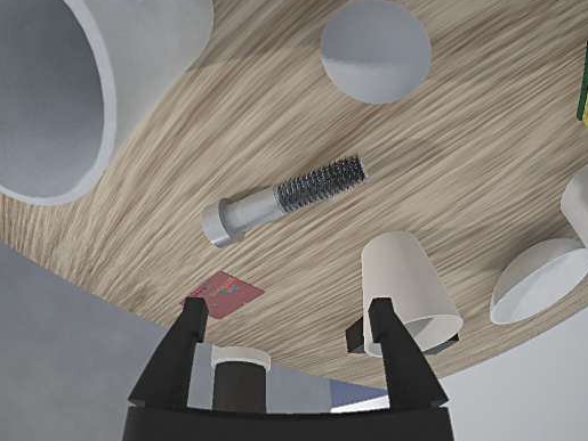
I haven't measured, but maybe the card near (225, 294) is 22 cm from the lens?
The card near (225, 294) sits 28.7 cm from the camera.
